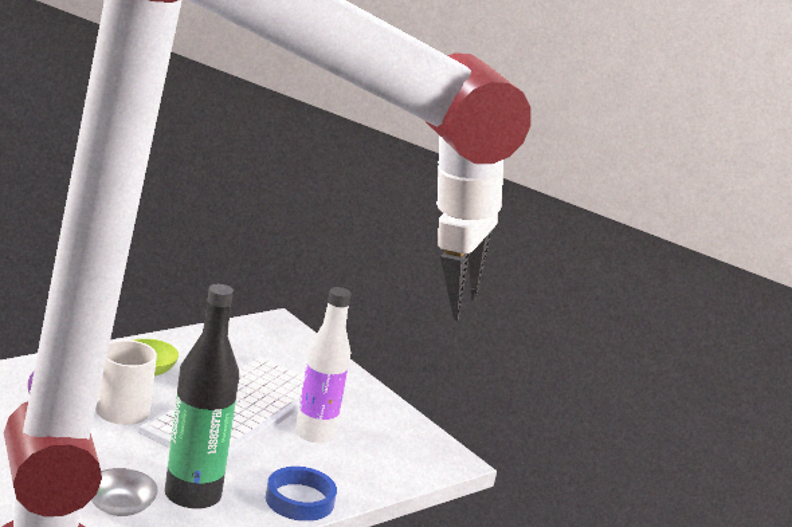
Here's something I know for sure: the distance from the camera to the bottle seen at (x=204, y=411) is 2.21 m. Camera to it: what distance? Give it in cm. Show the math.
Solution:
Distance from the camera ≈ 221.0 cm (as stated)
No estimate is needed, so the answer is 221.0 cm.
